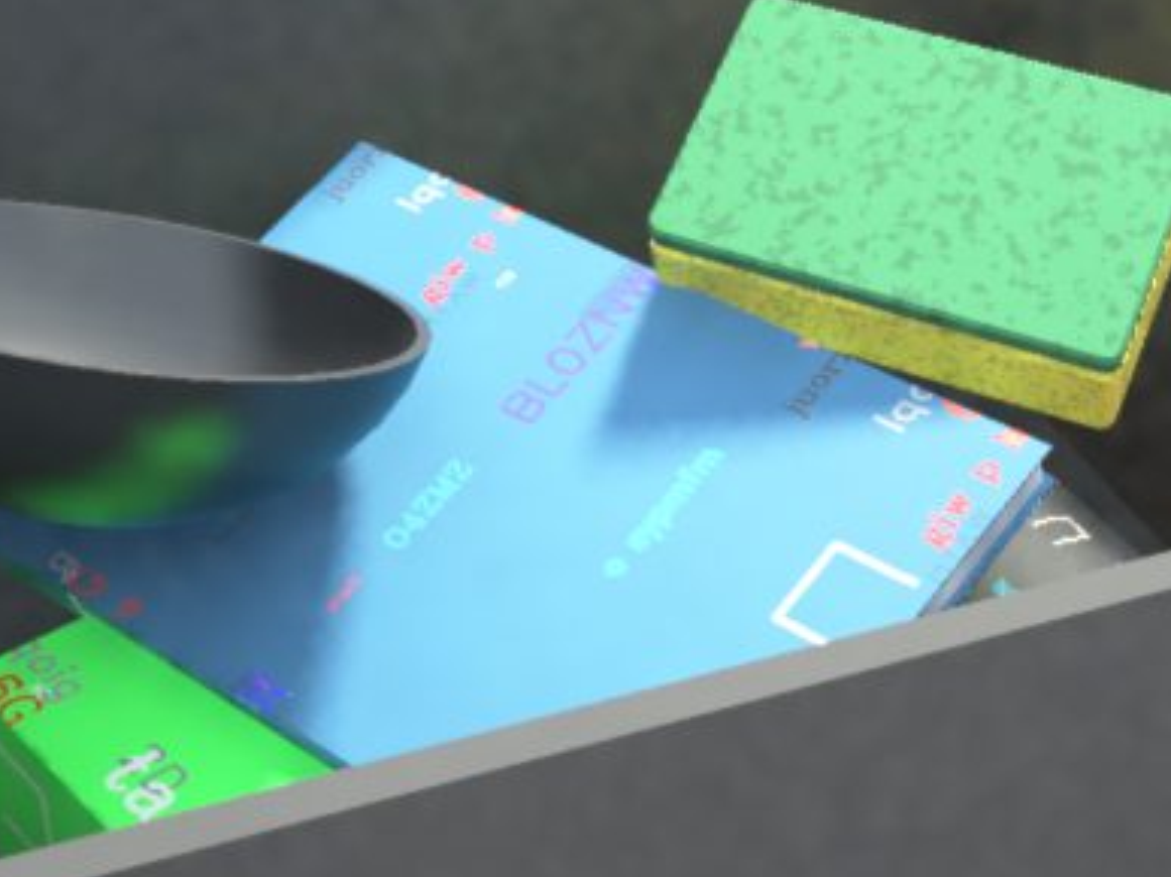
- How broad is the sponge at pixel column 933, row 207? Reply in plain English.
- Somewhere near 71 mm.
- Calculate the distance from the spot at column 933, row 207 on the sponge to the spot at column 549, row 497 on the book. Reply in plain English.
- It's about 101 mm.
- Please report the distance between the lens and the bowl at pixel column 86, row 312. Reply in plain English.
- Somewhere near 566 mm.
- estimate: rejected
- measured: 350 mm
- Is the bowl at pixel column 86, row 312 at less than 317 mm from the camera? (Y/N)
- N
